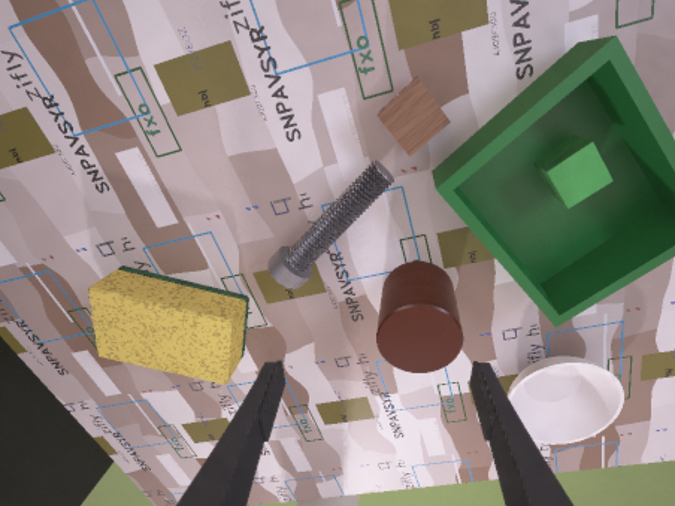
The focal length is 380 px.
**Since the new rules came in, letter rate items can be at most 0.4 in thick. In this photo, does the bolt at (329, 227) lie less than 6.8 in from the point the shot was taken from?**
No.

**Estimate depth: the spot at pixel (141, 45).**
Depth: 10.3 in.

